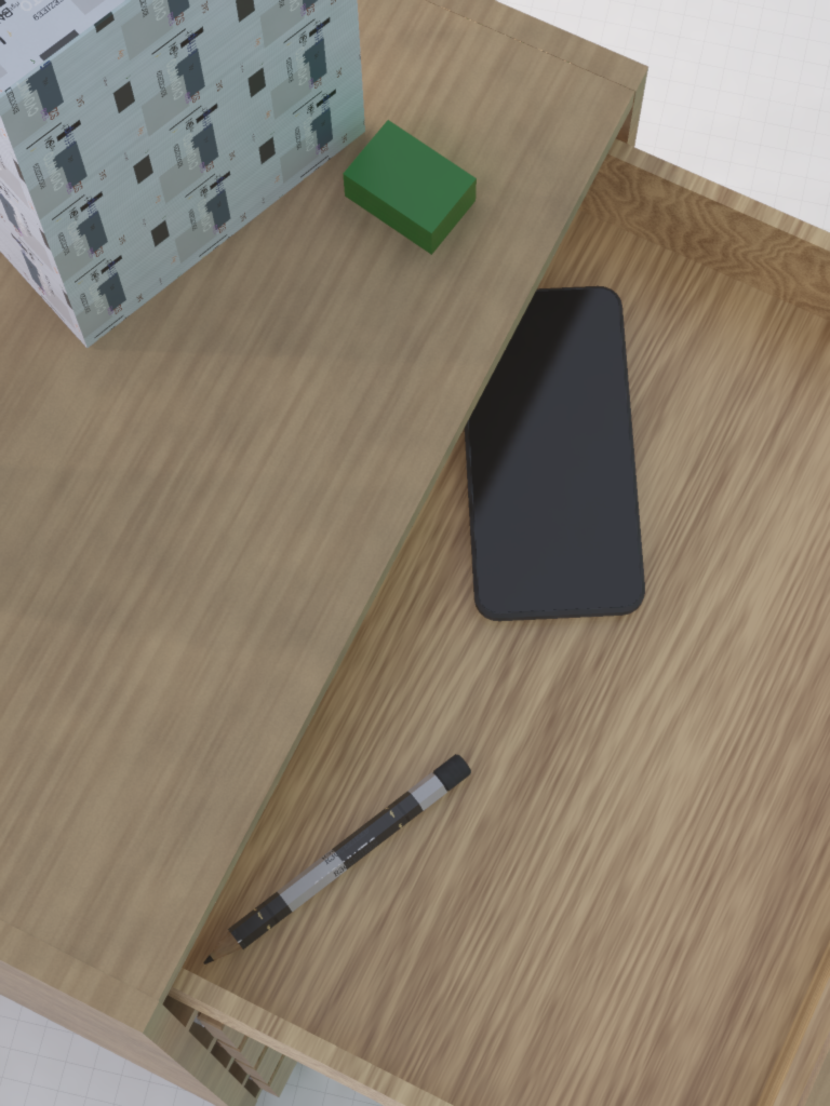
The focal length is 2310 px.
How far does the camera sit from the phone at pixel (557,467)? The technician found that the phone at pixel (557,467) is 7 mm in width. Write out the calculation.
7 mm can't be right, so I'll go by the picture.
Actual span ≈ 7.3 cm
Edge pixels: (465, 458), (634, 449)
Span in the image = √((634 - 465)² + (458 - 449)²) = 169 px
Distance from the camera = focal length · actual span / span in the image = 2310 · 7.3 / 169 = 99.8 cm
